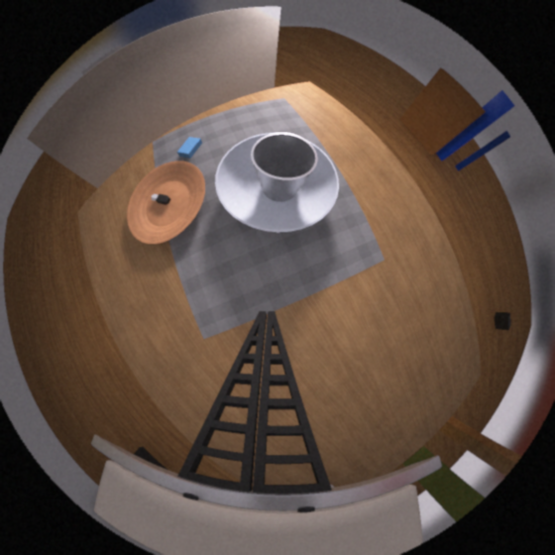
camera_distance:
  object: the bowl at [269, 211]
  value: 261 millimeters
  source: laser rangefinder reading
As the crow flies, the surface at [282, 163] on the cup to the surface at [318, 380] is 329 millimeters.
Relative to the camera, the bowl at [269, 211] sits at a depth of 261 millimeters.
